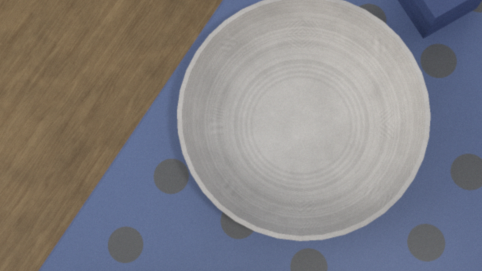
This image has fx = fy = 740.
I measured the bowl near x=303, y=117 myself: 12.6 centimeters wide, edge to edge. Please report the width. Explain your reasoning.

Physical size: about 12.6 cm, as given
There's nothing to calculate: the width is 12.6 cm.
